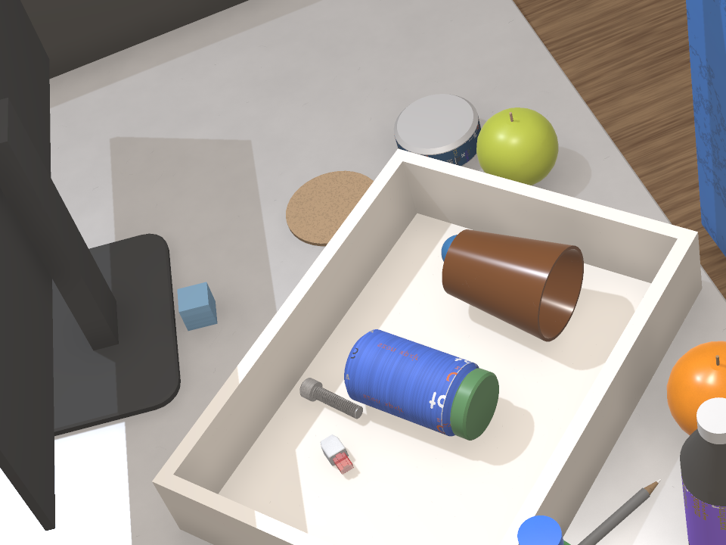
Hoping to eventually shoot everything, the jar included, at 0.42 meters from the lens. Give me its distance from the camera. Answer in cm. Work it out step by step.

Actual span ≈ 13.1 cm
Opposite edges: (347, 358), (494, 411)
Span in the image = √((494 − 347)² + (411 − 358)²) = 156 px
Focal length ≈ 1500 px
Distance = focal length × actual span ÷ span in the image = 1500 × 13.1 ÷ 156 = 126.0 cm
